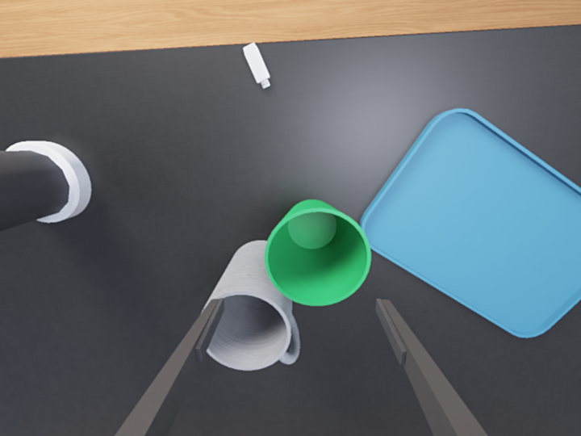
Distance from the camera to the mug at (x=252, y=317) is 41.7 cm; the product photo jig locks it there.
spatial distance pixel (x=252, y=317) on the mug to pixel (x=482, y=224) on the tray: 39.9 cm
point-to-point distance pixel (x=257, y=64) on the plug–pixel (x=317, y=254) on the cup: 29.4 cm
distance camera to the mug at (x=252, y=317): 41.7 cm
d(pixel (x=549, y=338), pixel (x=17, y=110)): 97.7 cm
